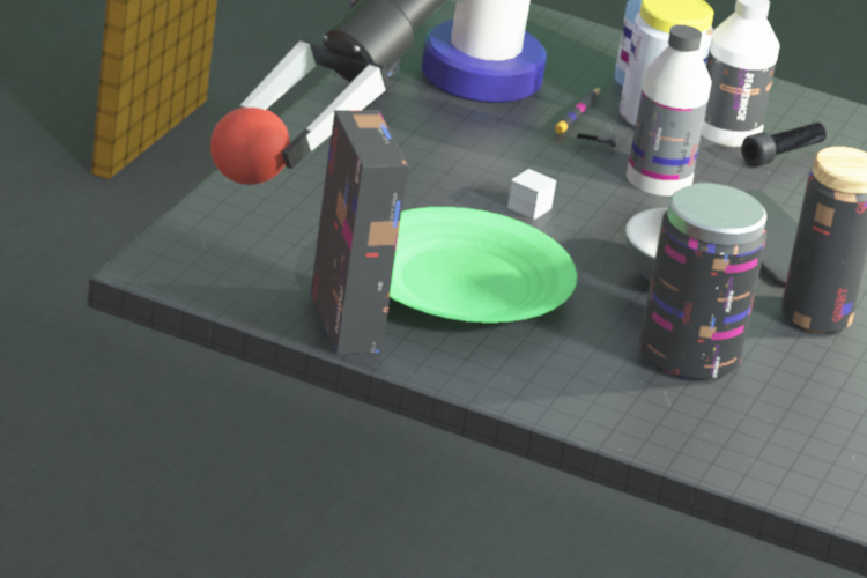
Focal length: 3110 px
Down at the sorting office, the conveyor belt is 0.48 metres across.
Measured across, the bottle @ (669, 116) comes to 0.06 metres.
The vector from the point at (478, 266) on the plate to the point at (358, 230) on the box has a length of 0.22 metres.
